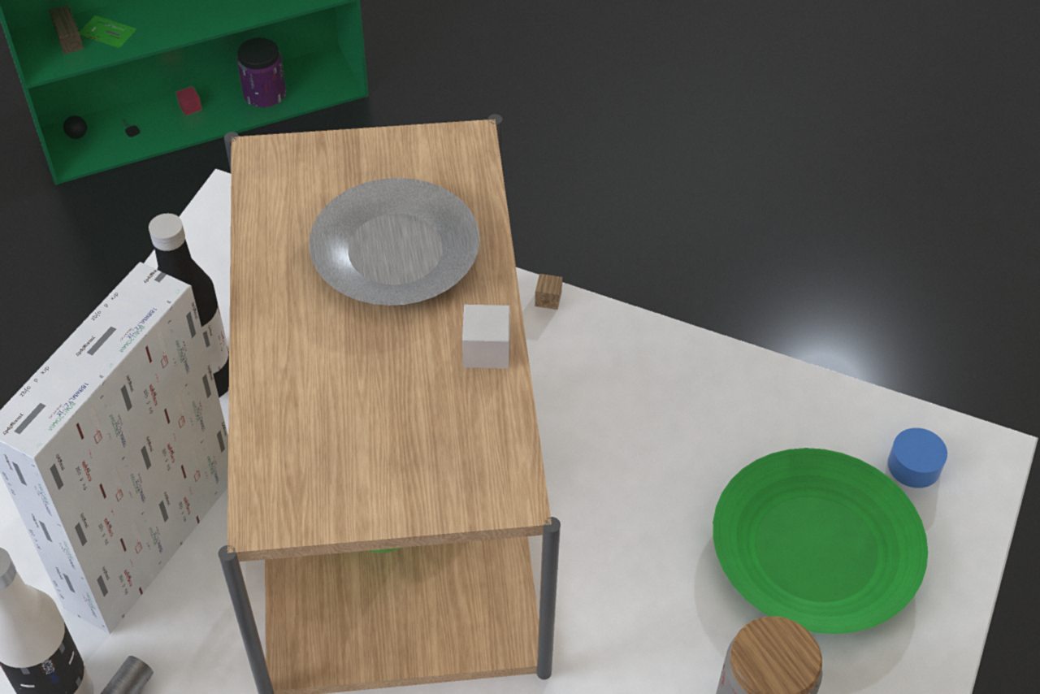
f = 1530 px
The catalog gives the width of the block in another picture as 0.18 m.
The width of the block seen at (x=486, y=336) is 0.04 m.
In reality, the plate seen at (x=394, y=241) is 0.15 m wide.
